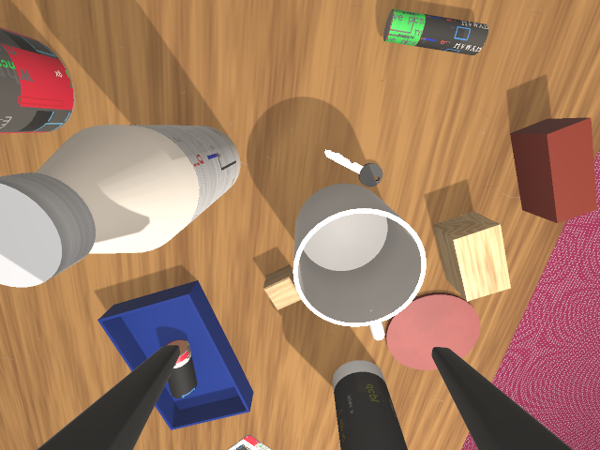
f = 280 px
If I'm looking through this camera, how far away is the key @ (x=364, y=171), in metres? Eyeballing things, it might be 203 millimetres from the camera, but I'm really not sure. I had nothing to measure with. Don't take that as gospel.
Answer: 0.23
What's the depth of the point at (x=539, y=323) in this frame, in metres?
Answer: 1.191
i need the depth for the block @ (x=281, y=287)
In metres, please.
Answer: 0.242
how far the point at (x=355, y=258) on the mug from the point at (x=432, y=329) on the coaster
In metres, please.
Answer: 0.114
